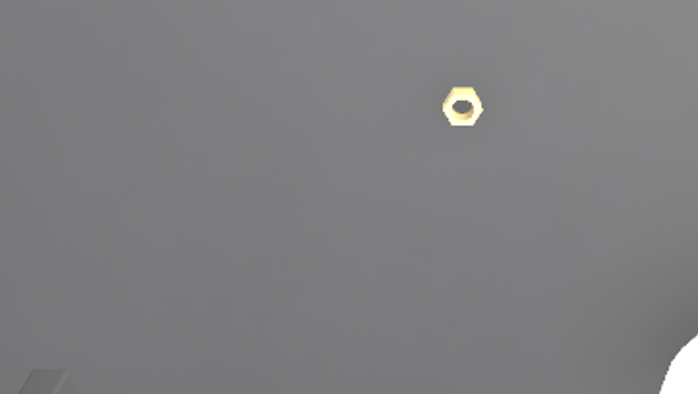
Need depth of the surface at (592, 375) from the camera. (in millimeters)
263
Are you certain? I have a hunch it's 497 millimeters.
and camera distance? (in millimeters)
263
